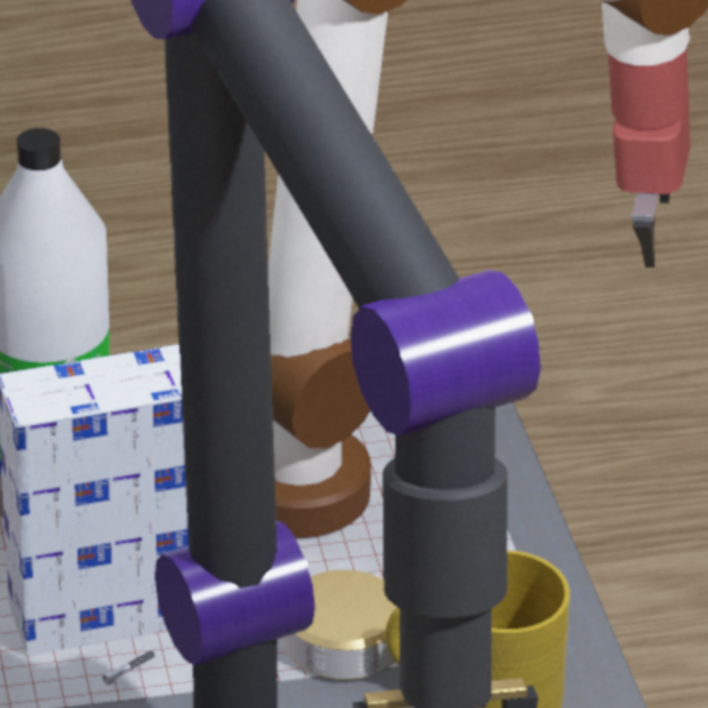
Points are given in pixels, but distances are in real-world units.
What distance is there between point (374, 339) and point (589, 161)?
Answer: That's roughly 2.7 meters.
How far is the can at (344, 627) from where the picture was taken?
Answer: The camera is 2.6 meters from the can at (344, 627).
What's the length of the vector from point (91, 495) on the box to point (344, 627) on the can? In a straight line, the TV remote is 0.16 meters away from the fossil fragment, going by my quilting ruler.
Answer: About 0.2 meters.
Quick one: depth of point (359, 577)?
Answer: It's about 2.7 meters away.
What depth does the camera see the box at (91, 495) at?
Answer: About 2.6 meters from the camera.
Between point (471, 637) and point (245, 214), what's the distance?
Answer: 0.3 meters or so.
